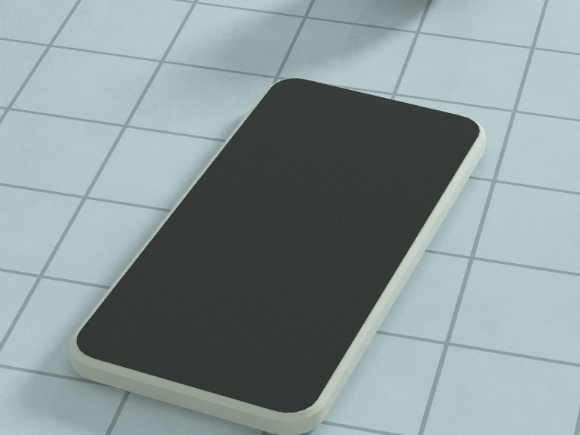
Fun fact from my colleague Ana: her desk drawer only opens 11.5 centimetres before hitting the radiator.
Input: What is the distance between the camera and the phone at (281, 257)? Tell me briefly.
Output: Close to 59 centimetres.
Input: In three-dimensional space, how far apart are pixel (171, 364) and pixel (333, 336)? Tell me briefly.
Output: Somewhere around 4.7 centimetres.
